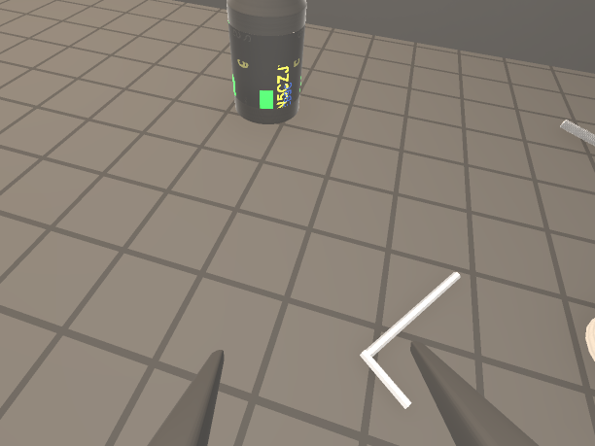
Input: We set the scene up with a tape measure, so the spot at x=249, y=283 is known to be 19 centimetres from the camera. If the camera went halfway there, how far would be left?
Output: 9.5 centimetres
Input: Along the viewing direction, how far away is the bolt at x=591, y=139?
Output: around 28.4 centimetres
